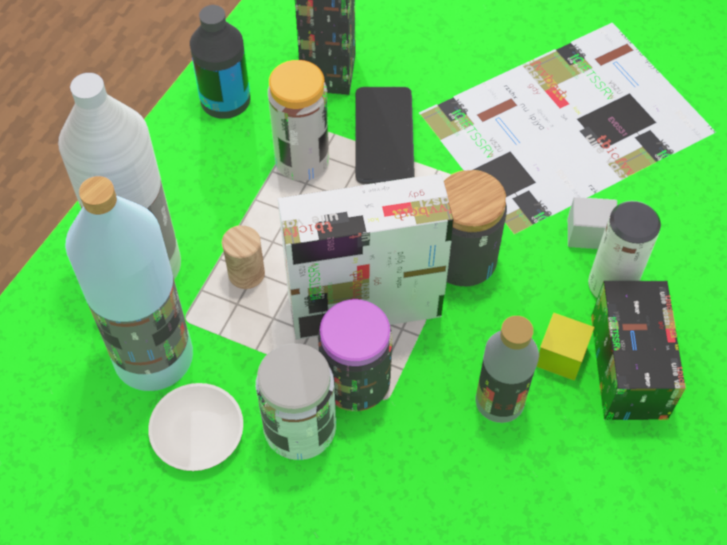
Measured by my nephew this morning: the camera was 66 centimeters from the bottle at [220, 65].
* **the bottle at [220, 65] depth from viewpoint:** 66 centimeters
